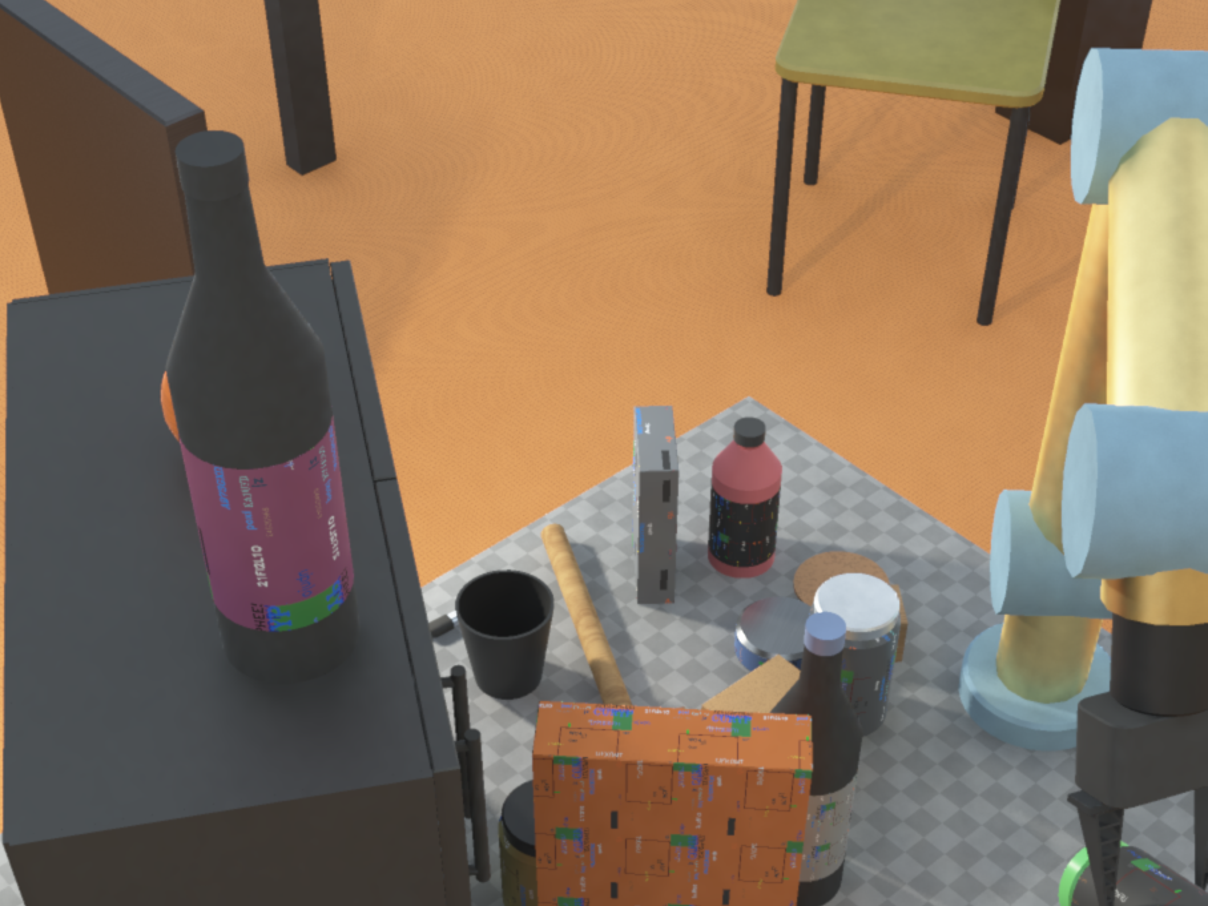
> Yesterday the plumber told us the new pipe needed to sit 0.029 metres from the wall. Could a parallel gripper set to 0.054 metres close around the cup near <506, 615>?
no
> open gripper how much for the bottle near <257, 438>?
0.073 metres
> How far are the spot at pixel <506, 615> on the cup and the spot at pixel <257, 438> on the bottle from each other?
0.899 metres
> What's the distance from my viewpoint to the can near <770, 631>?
1.777 metres
